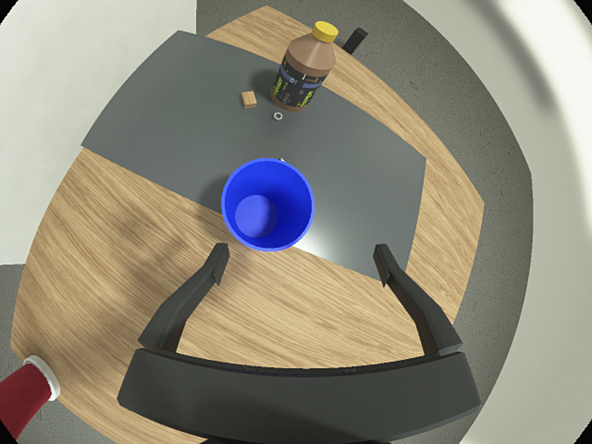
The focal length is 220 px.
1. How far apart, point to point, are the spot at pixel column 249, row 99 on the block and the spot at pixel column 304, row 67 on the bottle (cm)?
10.9 cm
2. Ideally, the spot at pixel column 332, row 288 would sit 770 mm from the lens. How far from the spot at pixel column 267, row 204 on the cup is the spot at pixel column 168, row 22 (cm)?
66.8 cm
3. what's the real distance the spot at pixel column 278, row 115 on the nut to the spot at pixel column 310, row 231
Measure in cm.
19 cm
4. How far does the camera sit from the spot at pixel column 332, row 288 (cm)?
32.3 cm
